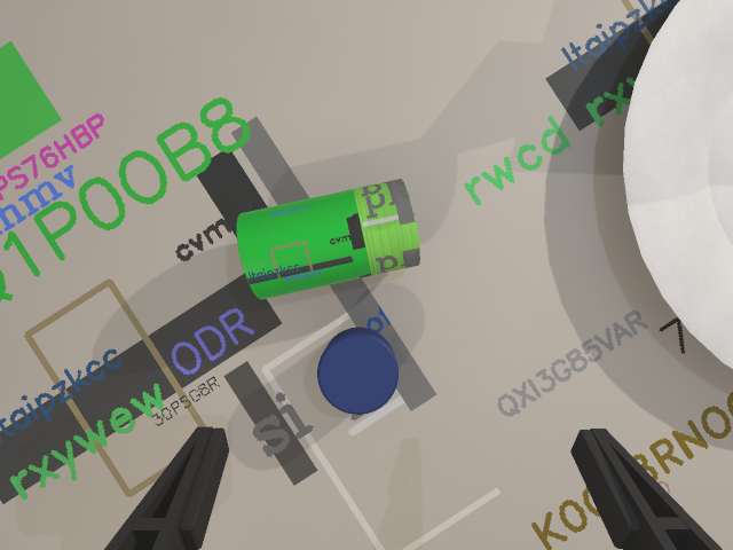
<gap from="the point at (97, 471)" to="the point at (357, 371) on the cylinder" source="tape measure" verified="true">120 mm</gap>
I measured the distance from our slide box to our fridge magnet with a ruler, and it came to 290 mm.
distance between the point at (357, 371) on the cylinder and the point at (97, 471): 120 mm.
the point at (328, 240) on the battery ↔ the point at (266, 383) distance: 72 mm.
